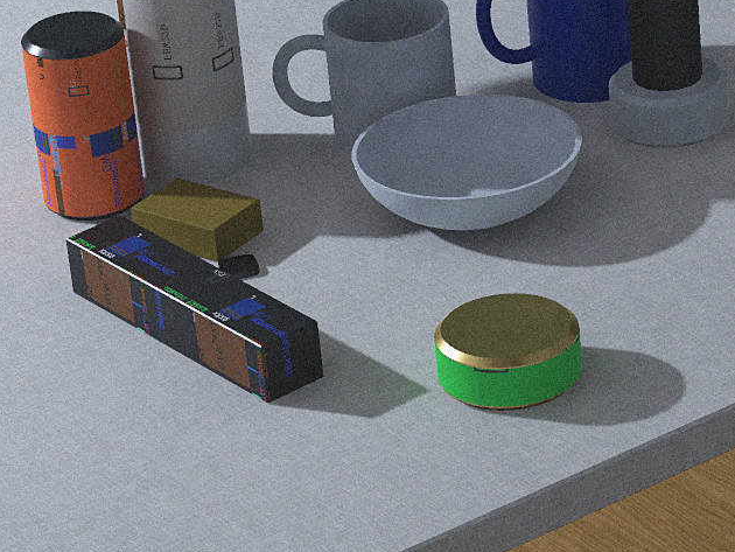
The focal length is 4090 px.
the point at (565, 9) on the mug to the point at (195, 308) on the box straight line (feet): 1.3
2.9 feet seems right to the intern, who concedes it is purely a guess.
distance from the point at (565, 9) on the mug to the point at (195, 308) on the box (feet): 1.3
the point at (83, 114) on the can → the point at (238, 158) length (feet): 0.4
